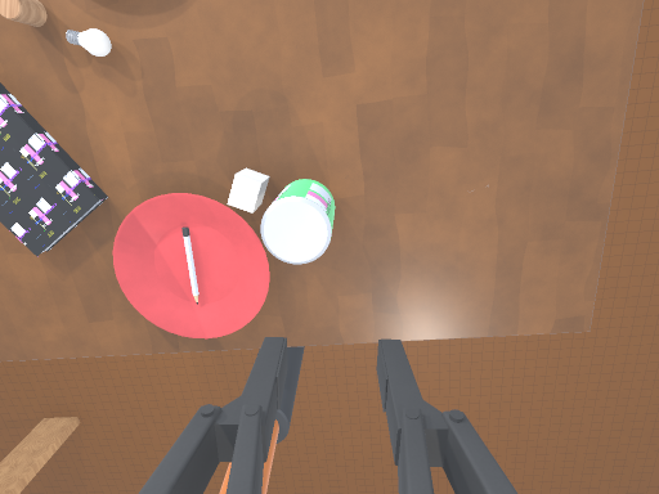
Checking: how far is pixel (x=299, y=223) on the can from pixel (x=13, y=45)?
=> approximately 40.4 centimeters
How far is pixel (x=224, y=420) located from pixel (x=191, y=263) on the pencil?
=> approximately 41.4 centimeters
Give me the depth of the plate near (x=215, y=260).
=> approximately 51.6 centimeters
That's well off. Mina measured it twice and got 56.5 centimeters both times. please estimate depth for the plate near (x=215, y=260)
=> 56.5 centimeters
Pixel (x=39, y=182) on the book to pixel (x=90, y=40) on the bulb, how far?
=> approximately 20.8 centimeters
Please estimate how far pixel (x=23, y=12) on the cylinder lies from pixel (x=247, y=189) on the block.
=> approximately 32.3 centimeters
